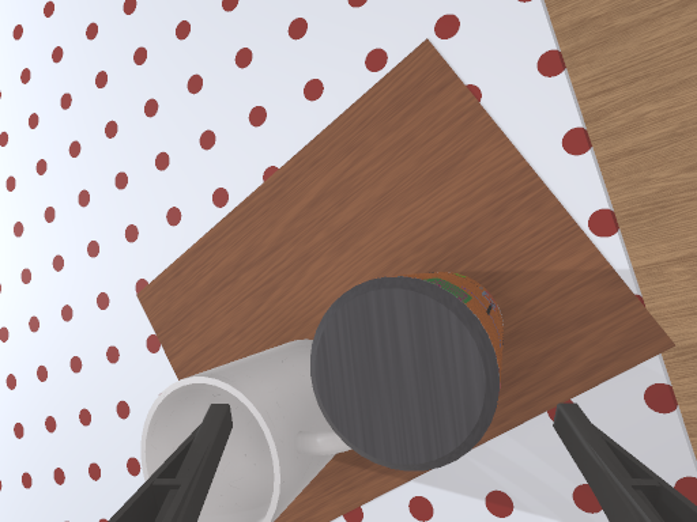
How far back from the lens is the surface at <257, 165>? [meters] 0.301 metres.
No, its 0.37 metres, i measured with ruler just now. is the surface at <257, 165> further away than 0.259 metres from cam Yes.
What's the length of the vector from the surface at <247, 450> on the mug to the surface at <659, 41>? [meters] 1.17 metres.
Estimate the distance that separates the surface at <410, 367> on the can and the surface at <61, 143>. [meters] 0.494 metres.
